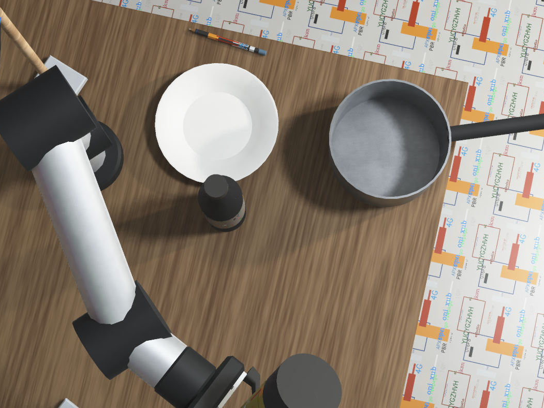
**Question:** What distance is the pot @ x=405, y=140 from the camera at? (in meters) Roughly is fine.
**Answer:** 1.8 m from the camera.

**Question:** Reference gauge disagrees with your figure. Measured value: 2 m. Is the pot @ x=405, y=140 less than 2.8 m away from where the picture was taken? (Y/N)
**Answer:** Y

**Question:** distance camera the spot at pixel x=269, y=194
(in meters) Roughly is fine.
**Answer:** Depth: 2 m.

